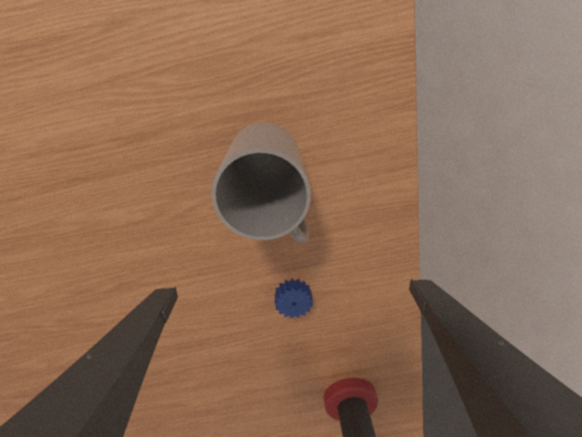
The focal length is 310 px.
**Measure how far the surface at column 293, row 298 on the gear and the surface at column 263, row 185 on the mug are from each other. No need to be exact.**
6 inches

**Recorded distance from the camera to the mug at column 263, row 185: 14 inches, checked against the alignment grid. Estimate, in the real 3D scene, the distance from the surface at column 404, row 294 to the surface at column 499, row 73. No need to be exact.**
23 inches

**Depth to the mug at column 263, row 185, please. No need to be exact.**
14 inches

